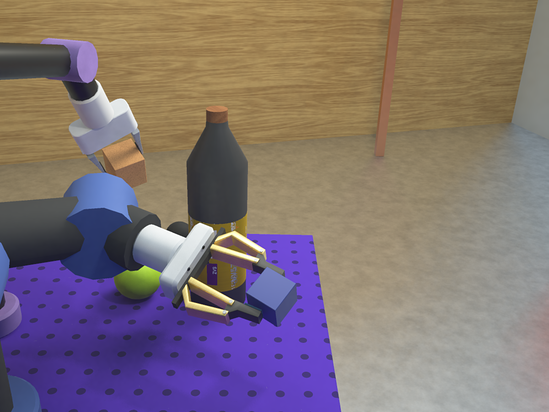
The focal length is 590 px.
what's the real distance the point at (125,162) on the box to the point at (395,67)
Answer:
3057 mm
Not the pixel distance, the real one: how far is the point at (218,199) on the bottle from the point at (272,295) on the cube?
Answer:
205 mm
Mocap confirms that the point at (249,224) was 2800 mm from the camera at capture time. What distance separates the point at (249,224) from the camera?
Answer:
2800 mm
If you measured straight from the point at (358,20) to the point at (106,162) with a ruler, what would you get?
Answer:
2823 mm
